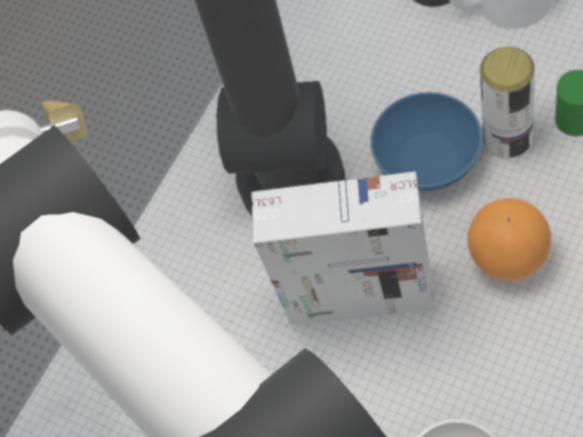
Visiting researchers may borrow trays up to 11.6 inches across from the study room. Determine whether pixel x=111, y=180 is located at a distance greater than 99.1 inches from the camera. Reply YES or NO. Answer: NO.
